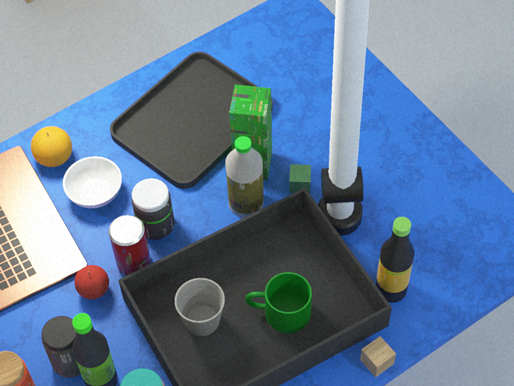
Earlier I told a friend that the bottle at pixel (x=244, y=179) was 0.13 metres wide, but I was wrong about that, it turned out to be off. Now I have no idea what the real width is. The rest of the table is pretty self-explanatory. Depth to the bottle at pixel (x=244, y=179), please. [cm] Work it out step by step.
Real span ≈ 6.7 cm
Endpoints: (226, 177), (262, 176)
Span in the image = √((262 − 226)² + (177 − 176)²) = 36 px
Focal length ≈ 1090 px
Depth = focal length × real span / span in the image = 1090 × 6.7 / 36 = 202.9 cm
